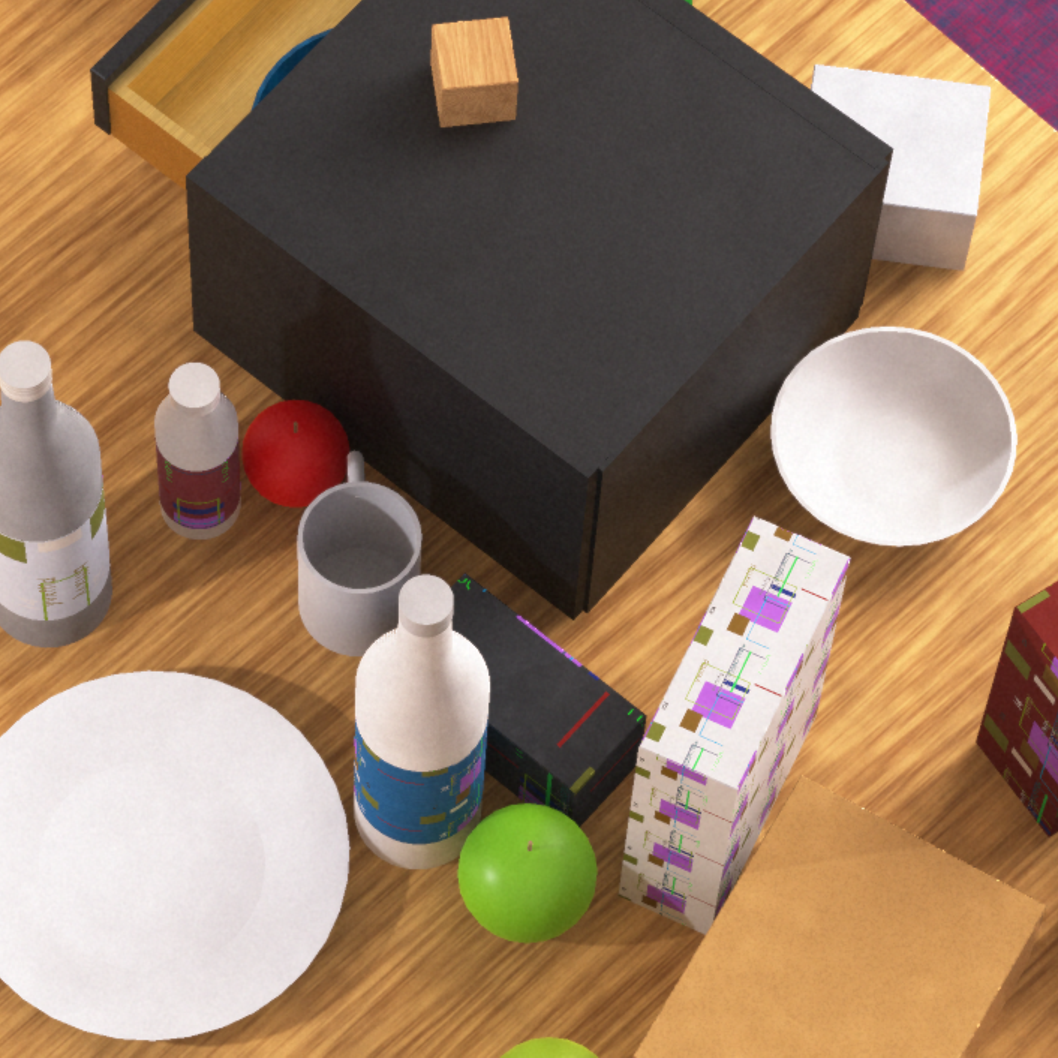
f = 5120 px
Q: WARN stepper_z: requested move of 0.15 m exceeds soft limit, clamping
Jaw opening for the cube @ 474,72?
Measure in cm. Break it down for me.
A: Depth ≈ 300.8 cm
Opposite edges: (433, 76), (514, 68)
Apparent span = sqrt((514 - 433)^2 + (76 - 68)^2) = 81 px
Physical span = depth * apparent span / focal length = 300.8 * 81 / 5120 = 4.8 cm
